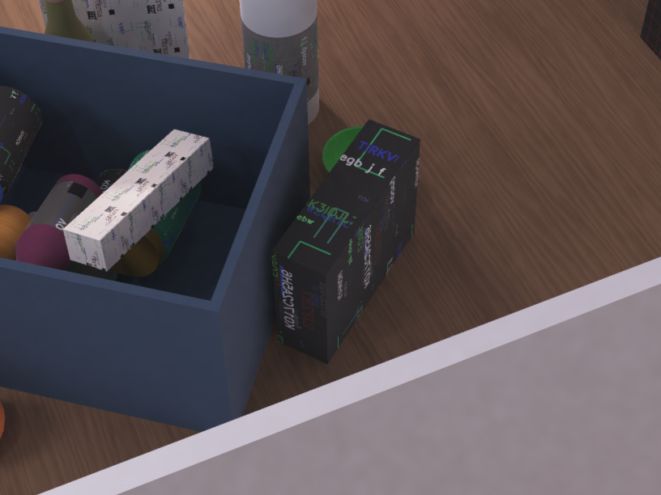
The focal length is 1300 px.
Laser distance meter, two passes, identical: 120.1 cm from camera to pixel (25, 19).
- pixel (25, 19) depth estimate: 120.1 cm
